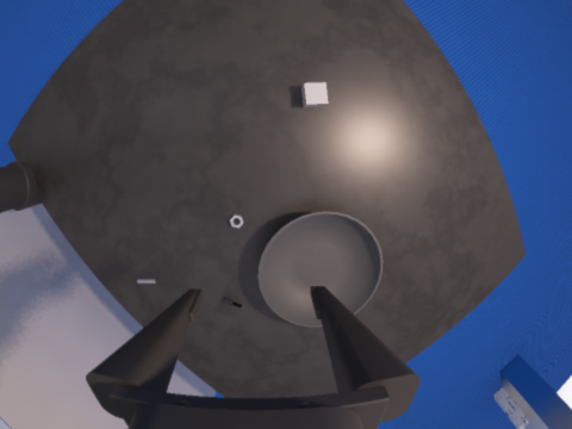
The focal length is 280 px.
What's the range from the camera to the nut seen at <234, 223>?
37.4 cm
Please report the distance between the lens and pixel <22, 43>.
76 cm
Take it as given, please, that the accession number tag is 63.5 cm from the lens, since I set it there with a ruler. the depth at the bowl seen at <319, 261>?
39.7 cm
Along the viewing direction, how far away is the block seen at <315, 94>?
32.1 cm
